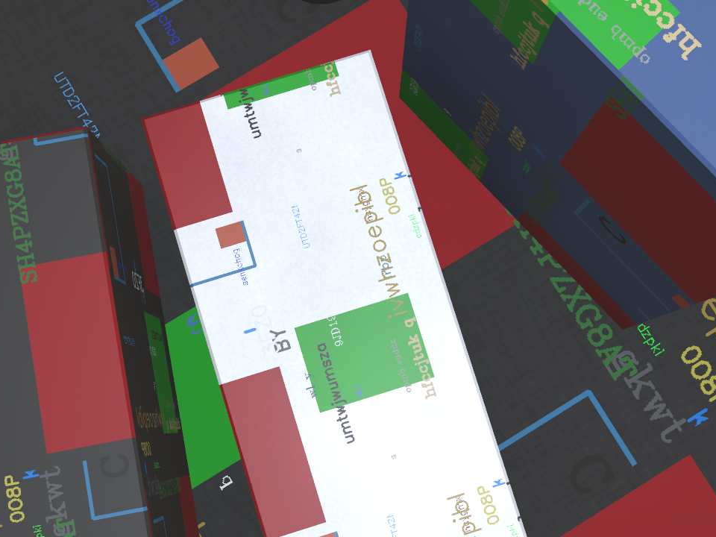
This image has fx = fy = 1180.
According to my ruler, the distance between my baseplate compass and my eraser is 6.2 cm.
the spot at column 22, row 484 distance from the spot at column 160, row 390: 5.8 cm
